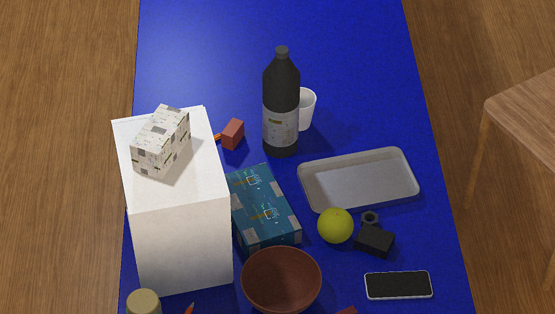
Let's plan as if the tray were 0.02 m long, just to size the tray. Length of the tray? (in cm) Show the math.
Distance from the camera ≈ 221.6 cm
Endpoints: (303, 192), (412, 171)
Apparent size = √((412 - 303)² + (192 - 171)²) = 111 px
Focal length ≈ 930 px
True size = distance from the camera · apparent size / focal length = 221.6 · 111 / 930 = 26.4 cm
